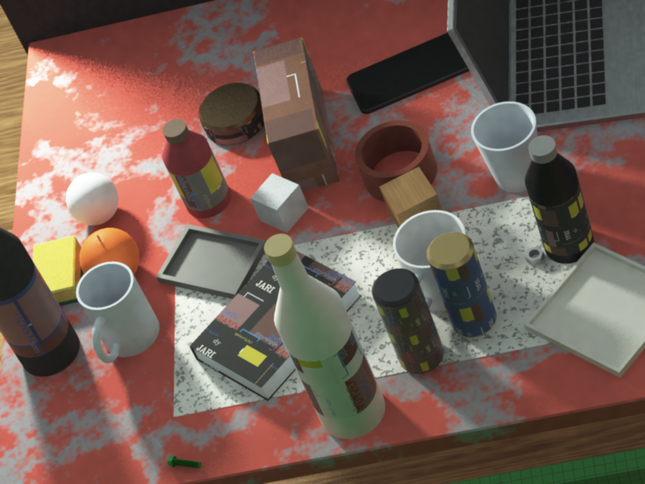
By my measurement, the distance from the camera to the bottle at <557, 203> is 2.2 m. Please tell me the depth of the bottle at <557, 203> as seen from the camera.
2.2 m

